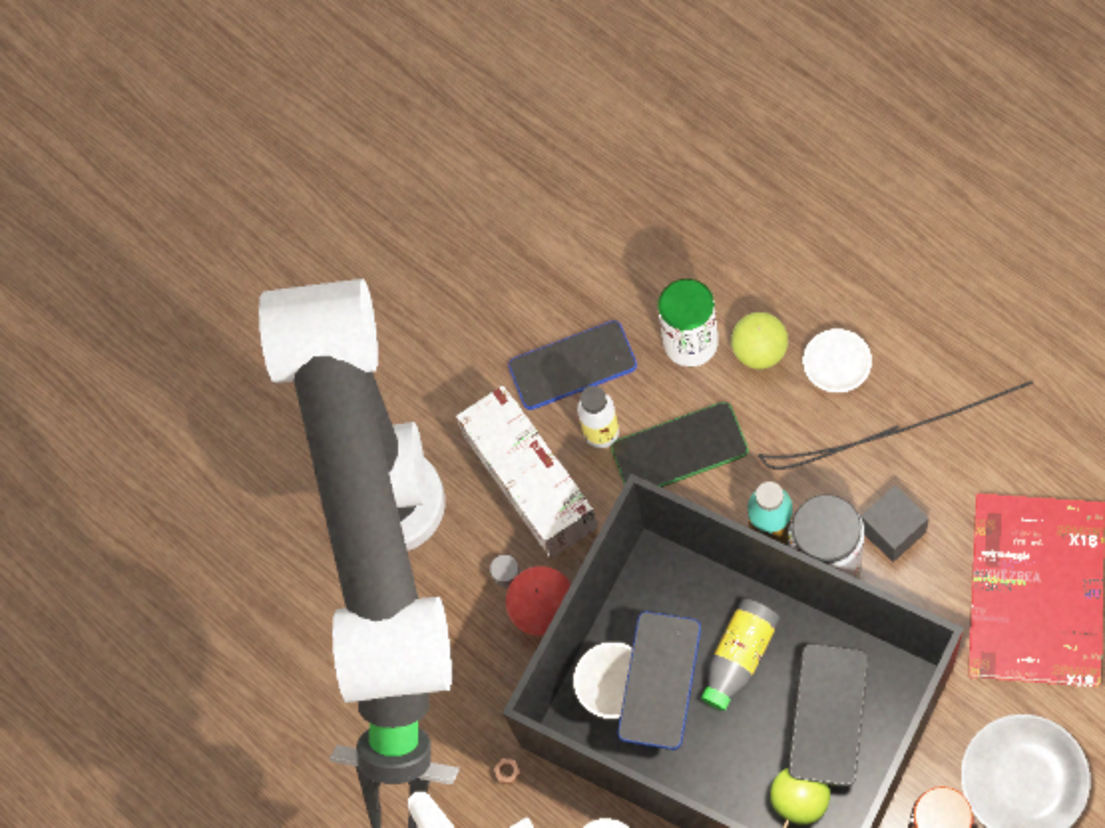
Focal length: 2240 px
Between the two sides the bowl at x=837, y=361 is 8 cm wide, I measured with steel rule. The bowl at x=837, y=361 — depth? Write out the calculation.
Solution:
True span ≈ 8.0 cm (given)
Edges: (805, 360), (871, 360)
Span in pixels = 871 - 805 = 66 px
Depth = focal length · true span / span in pixels = 2240 · 8.0 / 66 = 271.5 cm
